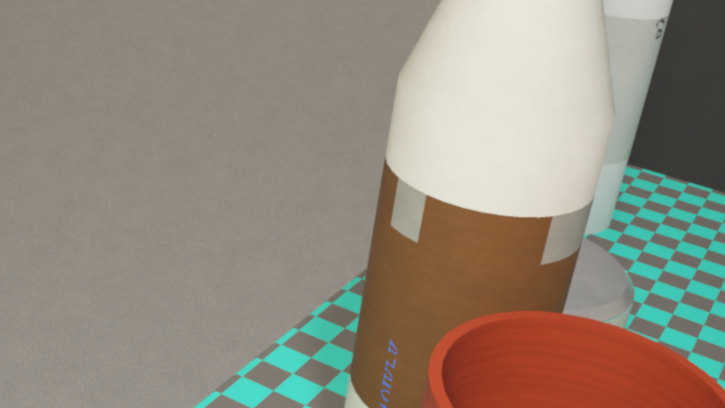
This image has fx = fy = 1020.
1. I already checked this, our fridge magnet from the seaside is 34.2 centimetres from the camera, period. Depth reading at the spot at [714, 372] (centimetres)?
43.2 centimetres
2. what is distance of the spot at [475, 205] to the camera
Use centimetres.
26.7 centimetres
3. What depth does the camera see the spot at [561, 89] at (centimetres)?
25.8 centimetres
